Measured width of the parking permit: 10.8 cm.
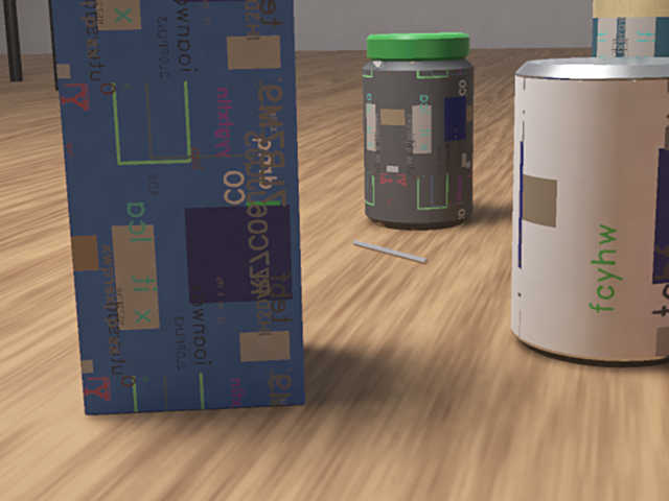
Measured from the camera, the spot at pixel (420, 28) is 382.6 cm away.
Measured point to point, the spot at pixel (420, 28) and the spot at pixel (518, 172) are 353.6 cm apart.
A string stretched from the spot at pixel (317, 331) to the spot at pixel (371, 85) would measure 23.1 cm.
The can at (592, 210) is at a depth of 36.4 cm.
